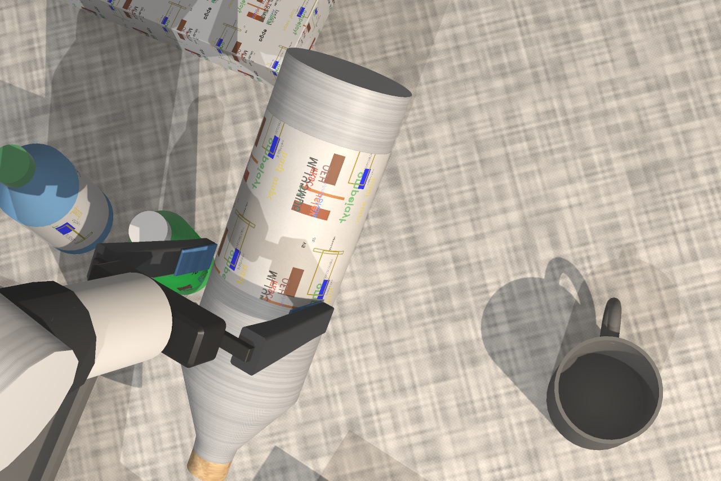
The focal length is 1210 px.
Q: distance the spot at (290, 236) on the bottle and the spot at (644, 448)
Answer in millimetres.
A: 374 mm or so.
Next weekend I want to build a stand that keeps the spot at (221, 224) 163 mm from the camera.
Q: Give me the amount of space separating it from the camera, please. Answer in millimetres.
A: Estimated at 1044 mm.
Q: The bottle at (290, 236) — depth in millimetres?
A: 785 mm, roughly.
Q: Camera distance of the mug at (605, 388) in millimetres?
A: Maybe 983 mm.
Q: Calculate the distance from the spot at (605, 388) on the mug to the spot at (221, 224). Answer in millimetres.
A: Somewhere around 352 mm.
